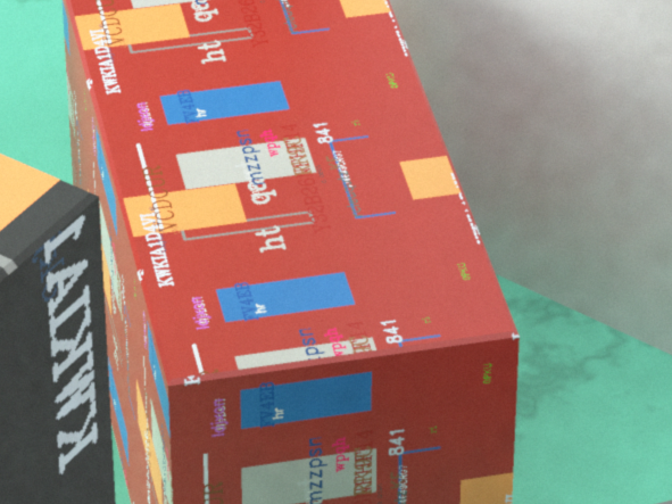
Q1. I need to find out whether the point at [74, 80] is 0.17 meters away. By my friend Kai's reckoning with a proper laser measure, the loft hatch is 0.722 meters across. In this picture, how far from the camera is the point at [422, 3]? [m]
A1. 0.722

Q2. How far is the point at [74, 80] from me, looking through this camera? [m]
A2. 0.694

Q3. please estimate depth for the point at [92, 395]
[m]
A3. 0.475

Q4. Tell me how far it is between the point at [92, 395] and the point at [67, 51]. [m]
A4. 0.233

